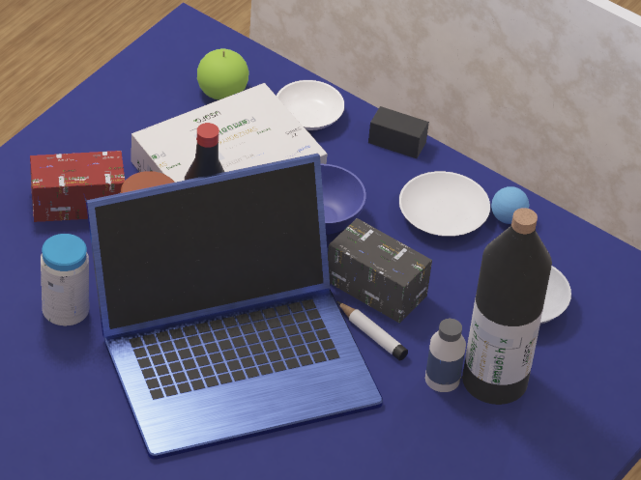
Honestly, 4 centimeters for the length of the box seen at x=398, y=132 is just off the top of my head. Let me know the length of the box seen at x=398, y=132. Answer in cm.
8 centimeters
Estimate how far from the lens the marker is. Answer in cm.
320 centimeters
